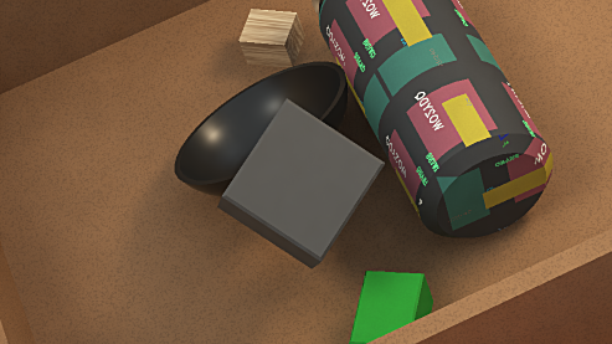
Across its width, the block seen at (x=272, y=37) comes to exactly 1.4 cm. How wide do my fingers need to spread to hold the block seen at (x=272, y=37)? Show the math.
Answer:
True size = 1.4 cm (given)
No estimate is needed, so the answer is 1.4 cm.
